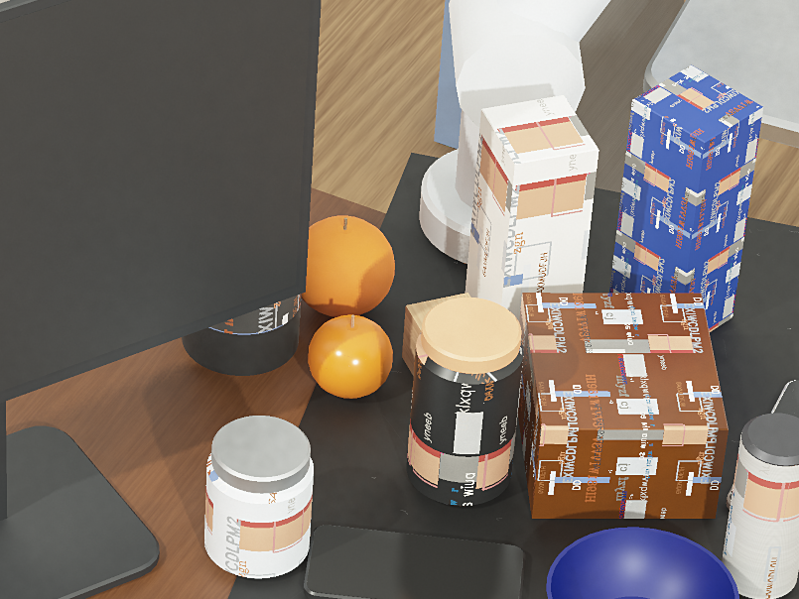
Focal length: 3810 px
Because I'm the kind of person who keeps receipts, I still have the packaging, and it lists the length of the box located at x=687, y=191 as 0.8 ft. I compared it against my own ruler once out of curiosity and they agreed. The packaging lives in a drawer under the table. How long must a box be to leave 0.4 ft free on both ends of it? It works out to 1.6 ft.
